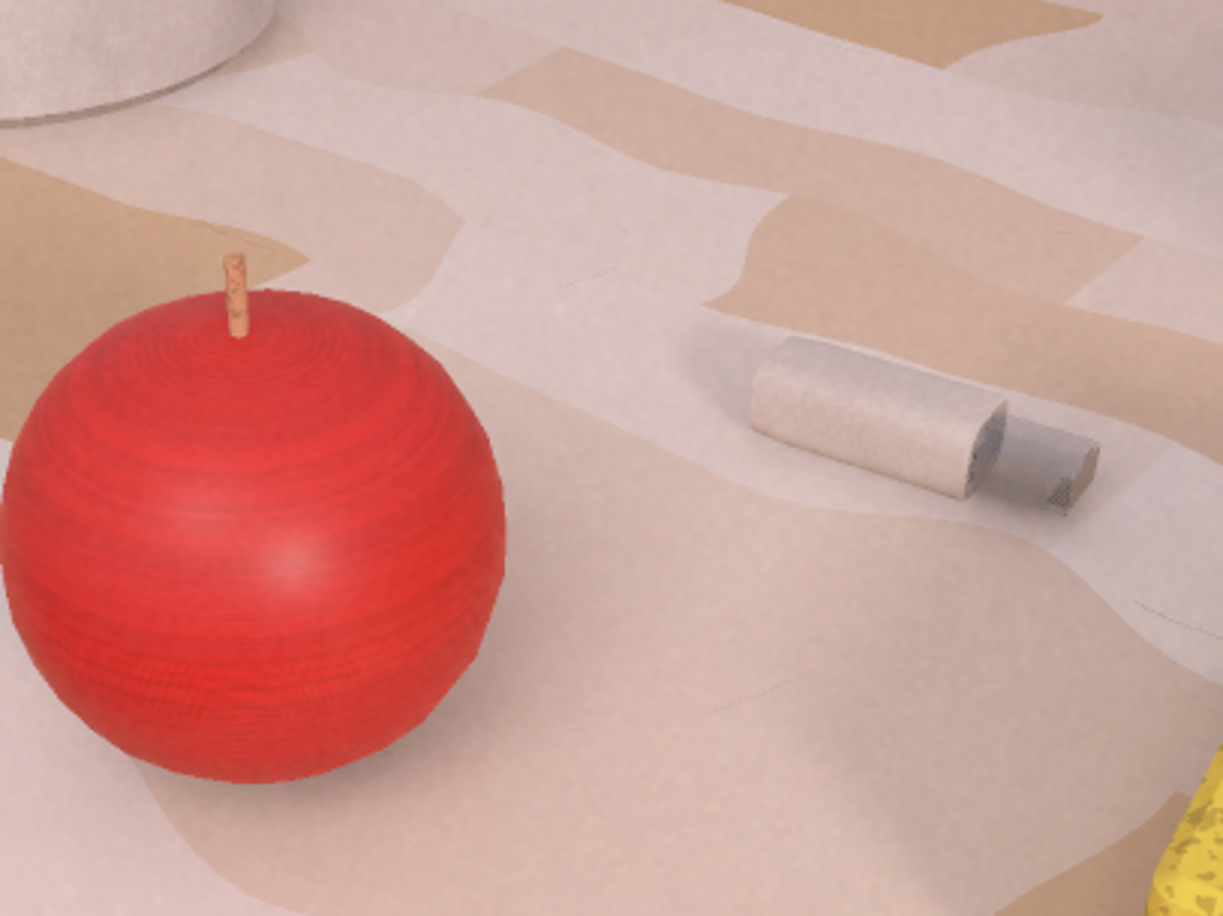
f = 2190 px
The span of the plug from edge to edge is 1.7 centimetres.
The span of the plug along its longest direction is 5.2 centimetres.
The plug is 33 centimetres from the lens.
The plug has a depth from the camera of 33 centimetres.
